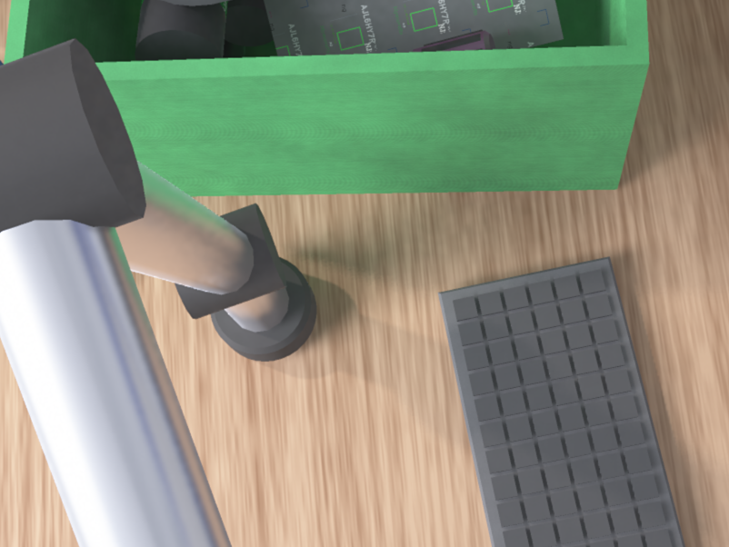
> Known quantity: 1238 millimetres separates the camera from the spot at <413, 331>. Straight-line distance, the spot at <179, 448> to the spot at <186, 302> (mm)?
A straight line from the spot at <179, 448> to the spot at <186, 302> would be 541 millimetres long.
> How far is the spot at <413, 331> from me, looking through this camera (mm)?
The camera depth at the spot at <413, 331> is 1238 millimetres.
